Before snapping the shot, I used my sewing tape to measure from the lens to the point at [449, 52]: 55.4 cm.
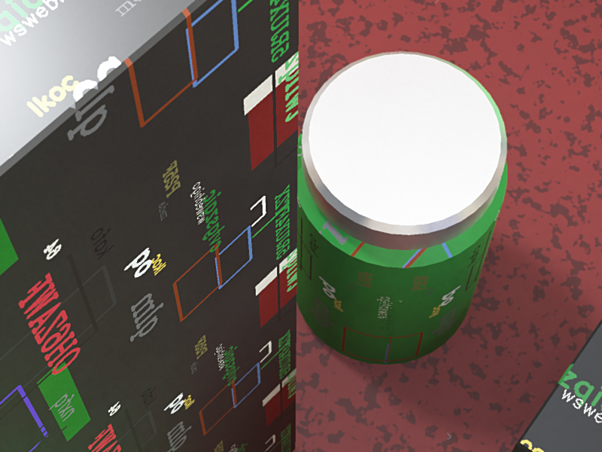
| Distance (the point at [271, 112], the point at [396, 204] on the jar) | 14.6 cm |
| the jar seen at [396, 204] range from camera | 40.4 cm |
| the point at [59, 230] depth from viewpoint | 22.7 cm |
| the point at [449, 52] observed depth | 55.4 cm |
